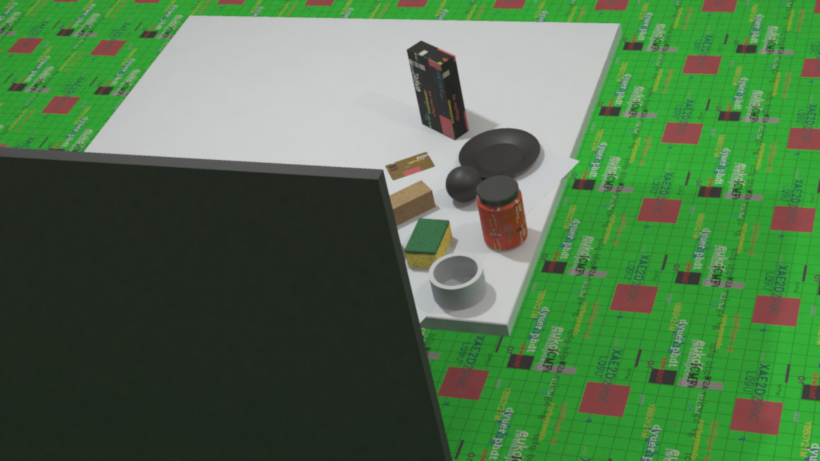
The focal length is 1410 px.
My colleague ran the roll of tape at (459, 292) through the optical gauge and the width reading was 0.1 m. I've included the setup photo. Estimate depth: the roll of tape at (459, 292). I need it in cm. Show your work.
Physical span = 10.0 cm (as stated)
Edges: (431, 286), (484, 276)
Span in pixels = √((484 − 431)² + (286 − 276)²) = 54 px
Depth = focal length × physical span ÷ span in pixels = 1410 × 10.0 ÷ 54 = 261.1 cm
